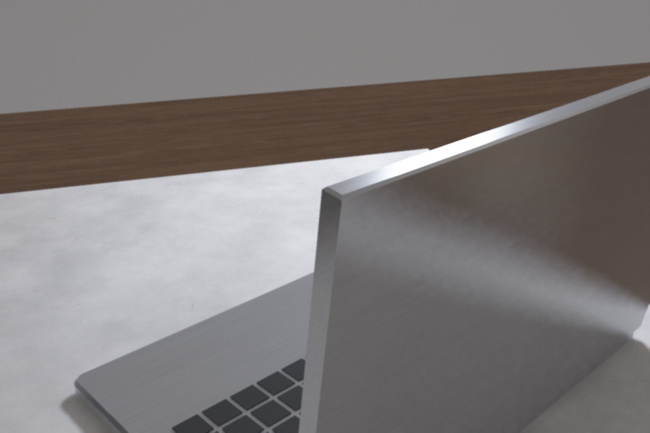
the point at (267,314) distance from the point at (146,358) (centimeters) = 8.7
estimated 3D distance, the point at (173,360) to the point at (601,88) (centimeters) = 487.6
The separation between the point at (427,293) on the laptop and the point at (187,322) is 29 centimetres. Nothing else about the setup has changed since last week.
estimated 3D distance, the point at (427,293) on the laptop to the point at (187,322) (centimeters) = 29
